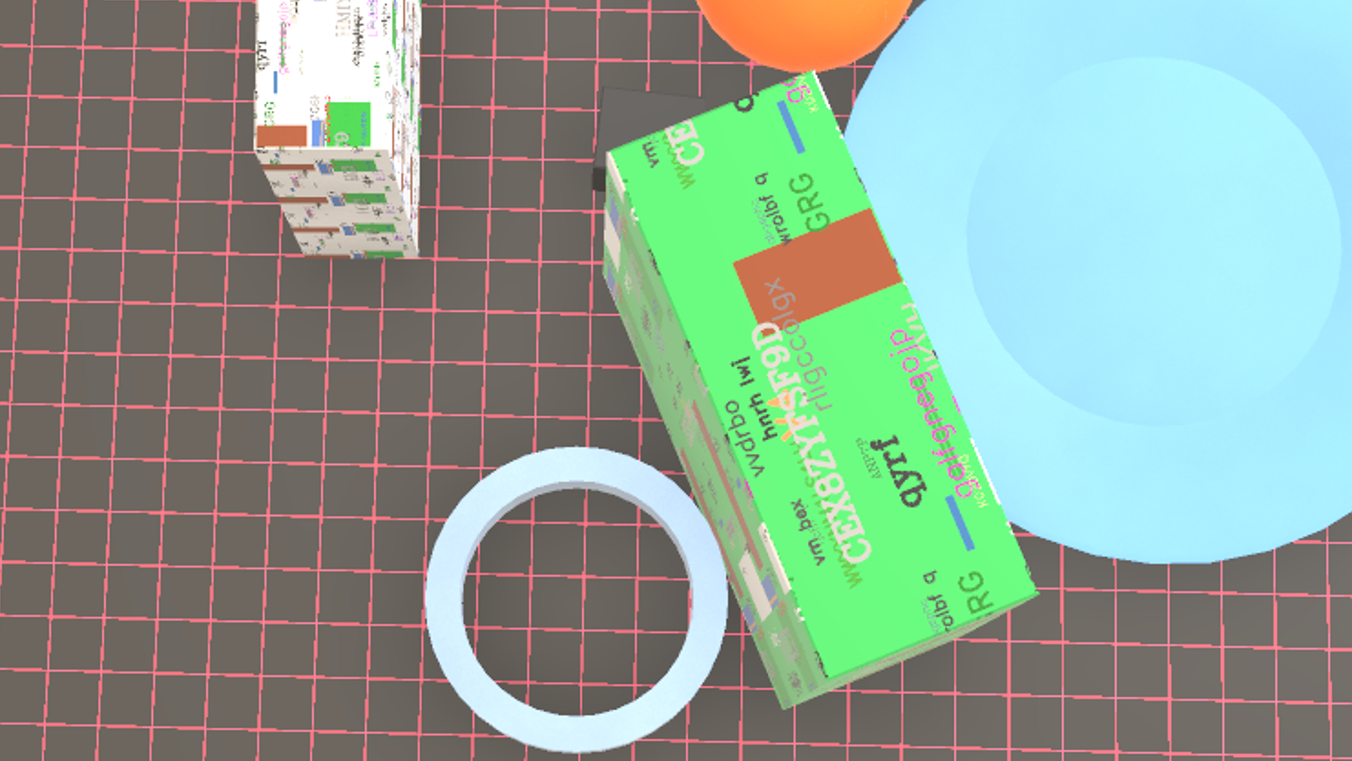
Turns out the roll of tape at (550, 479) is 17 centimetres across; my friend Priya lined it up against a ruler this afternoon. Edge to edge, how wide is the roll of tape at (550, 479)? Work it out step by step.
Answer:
Real size ≈ 17.0 cm, as given
No estimate is needed, so the answer is 17.0 cm.
